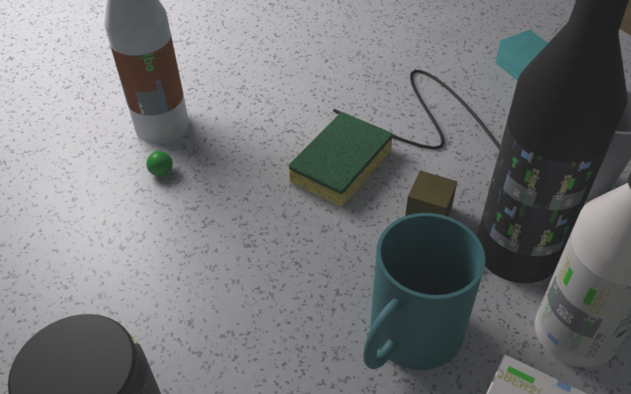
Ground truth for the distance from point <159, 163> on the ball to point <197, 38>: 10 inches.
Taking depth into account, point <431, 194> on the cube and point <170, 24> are 18.1 inches apart.
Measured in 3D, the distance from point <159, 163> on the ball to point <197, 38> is 10 inches.
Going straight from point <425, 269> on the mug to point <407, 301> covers 3.7 inches.
